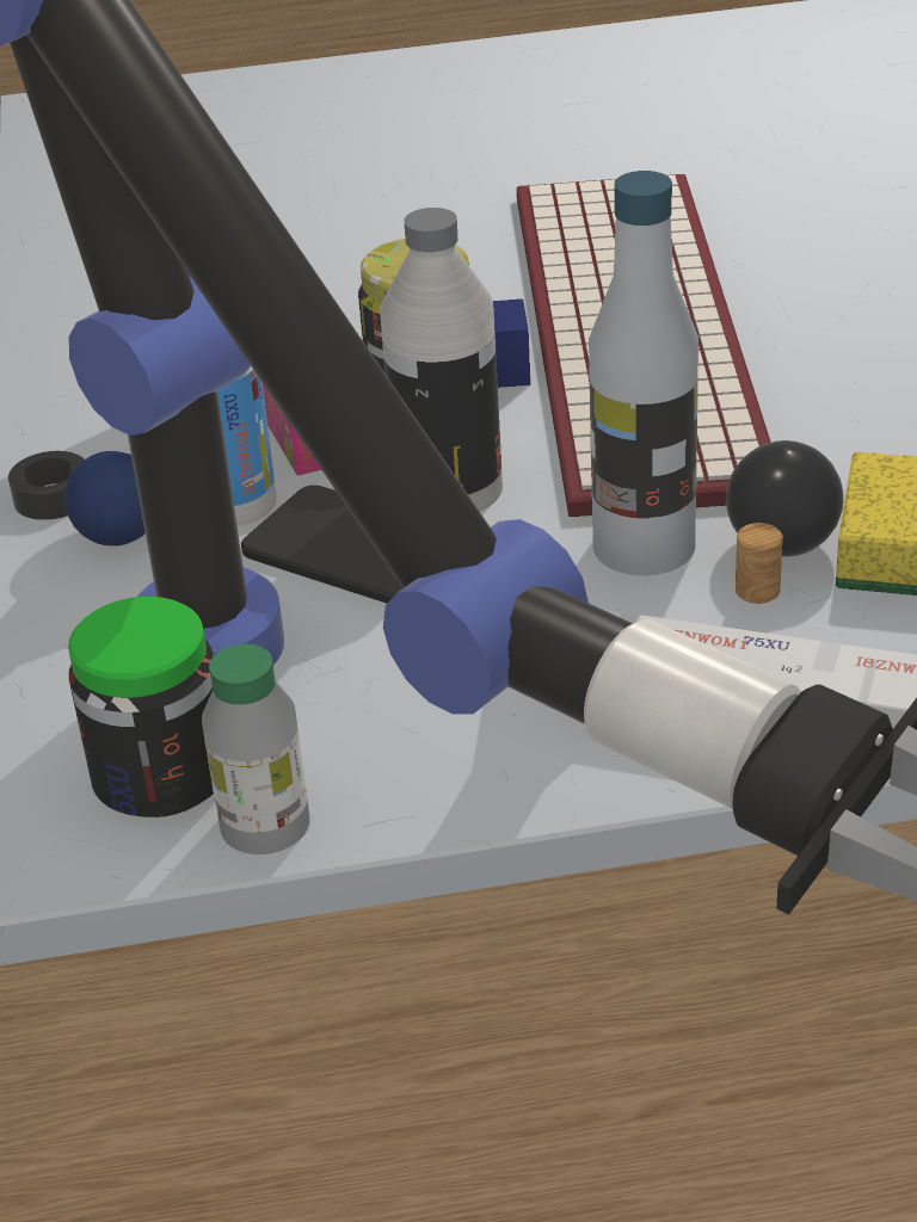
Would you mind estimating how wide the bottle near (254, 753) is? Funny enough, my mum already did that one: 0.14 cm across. About 4.4 cm, going by the photo. Is 0.14 cm a typo?
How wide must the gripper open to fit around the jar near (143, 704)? 6.3 cm
